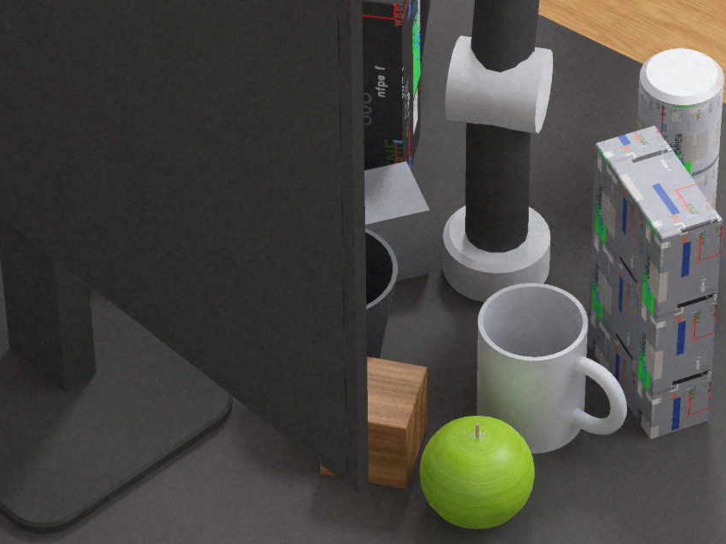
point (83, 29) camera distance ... 7.4 ft
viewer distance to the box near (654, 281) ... 7.9 ft
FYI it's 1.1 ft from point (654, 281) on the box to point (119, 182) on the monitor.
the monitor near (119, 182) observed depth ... 7.6 ft
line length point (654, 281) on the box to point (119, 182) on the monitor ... 1.1 ft
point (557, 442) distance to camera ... 8.2 ft
